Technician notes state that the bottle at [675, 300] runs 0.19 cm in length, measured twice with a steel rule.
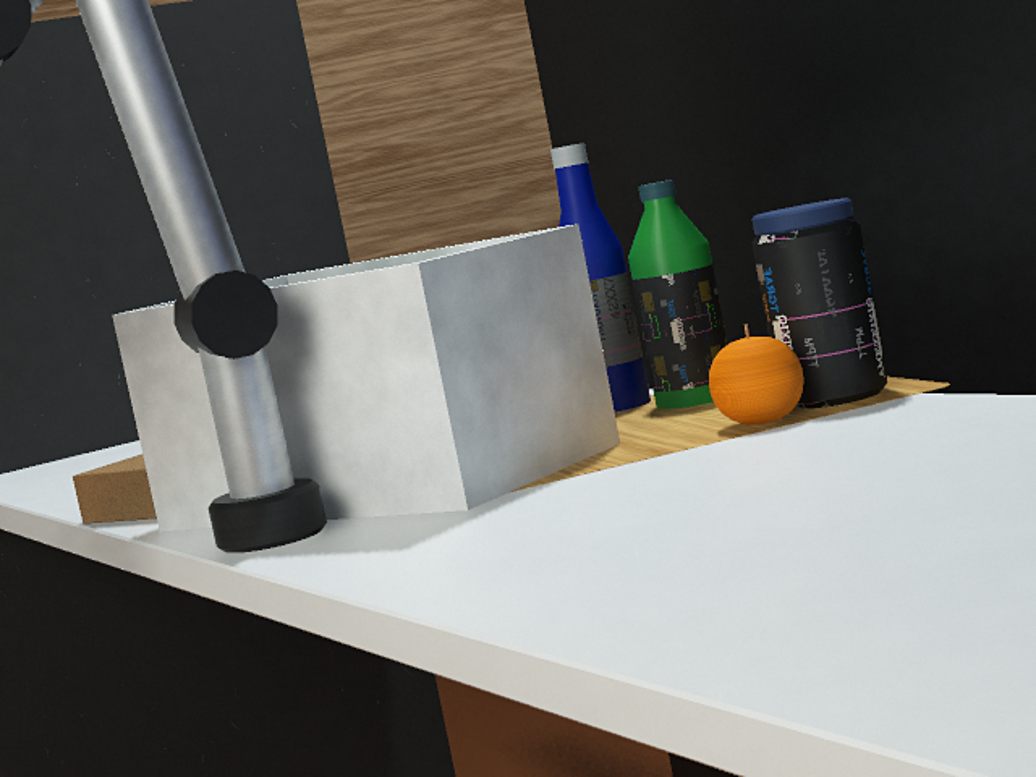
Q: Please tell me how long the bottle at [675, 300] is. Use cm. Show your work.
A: 0.19 cm can't be right, so I'll go by the picture.
Depth ≈ 154.4 cm
Endpoints: (655, 184), (697, 403)
Span in pixels = √((697 − 655)² + (403 − 184)²) = 223 px
Focal length ≈ 1860 px
Physical span = depth × span in pixels ÷ focal length = 154.4 × 223 ÷ 1860 = 18.5 cm
